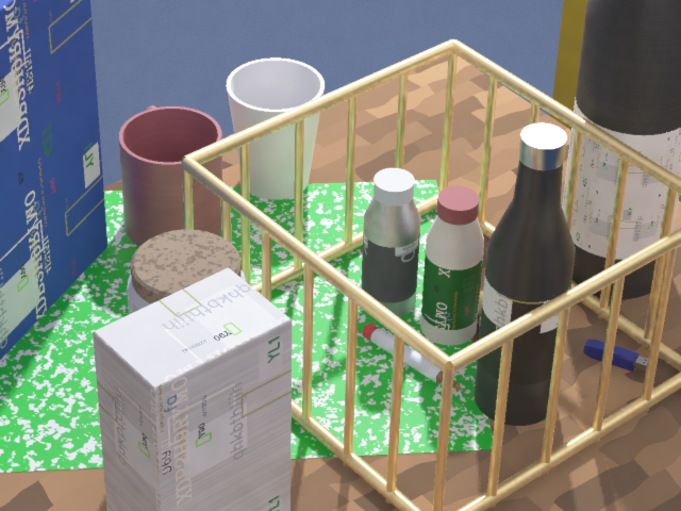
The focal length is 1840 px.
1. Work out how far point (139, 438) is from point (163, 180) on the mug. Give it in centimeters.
About 34.7 cm
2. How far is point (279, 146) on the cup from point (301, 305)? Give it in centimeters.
About 14.3 cm
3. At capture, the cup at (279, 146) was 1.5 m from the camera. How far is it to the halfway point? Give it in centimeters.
75 cm
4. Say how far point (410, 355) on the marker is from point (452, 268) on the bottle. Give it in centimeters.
About 7.4 cm
